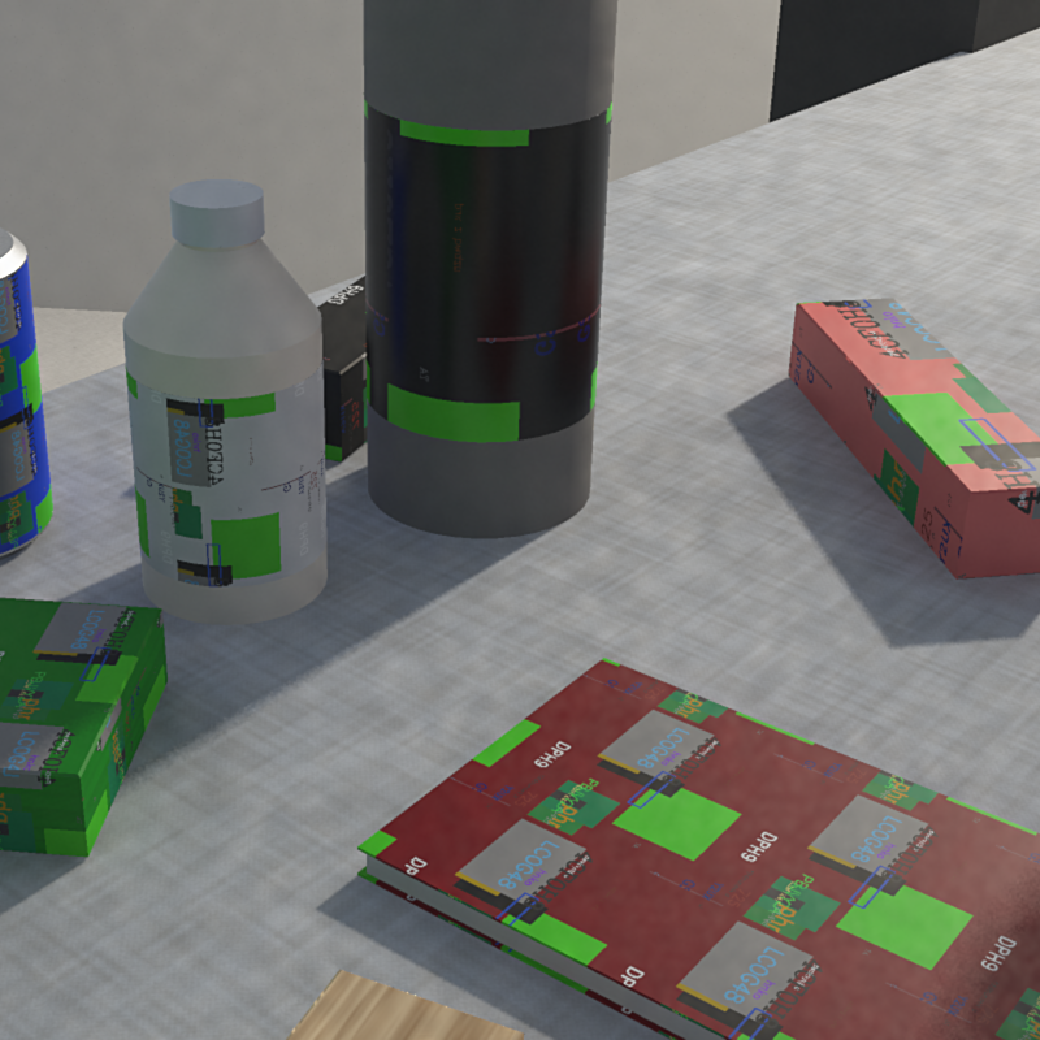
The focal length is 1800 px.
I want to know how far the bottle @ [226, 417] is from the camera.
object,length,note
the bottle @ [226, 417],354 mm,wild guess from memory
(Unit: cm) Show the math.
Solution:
Actual span ≈ 14.9 cm
Endpoints: (218, 179), (231, 624)
Apparent span = √((231 − 218)² + (624 − 179)²) = 445 px
Depth = focal length × actual span / apparent span = 1800 × 14.9 / 445 = 60.3 cm
